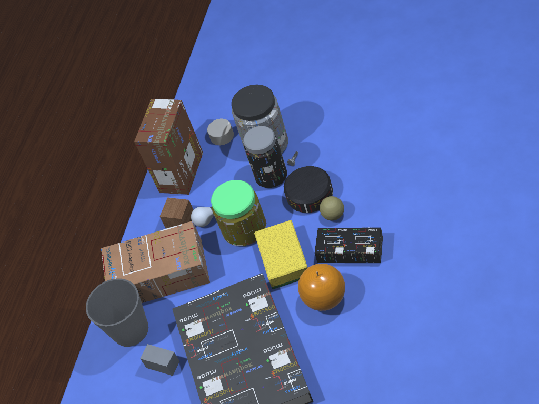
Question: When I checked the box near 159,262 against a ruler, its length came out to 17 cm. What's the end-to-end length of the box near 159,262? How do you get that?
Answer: Physical size ≈ 17.0 cm (from the question)
So the length is 17.0 cm.
